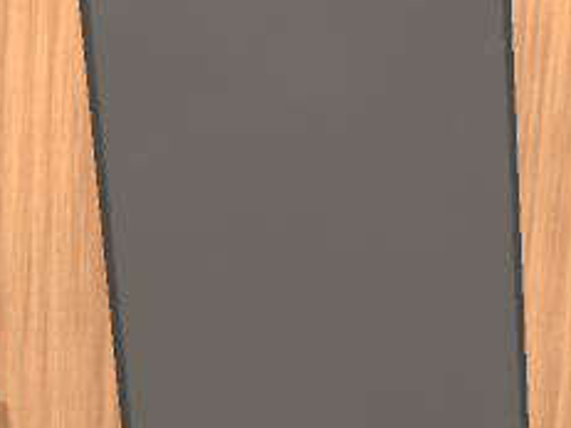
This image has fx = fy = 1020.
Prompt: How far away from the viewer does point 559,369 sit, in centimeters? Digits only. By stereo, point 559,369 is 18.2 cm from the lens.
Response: 18.2

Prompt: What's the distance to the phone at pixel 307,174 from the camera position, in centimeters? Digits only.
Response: 16.3

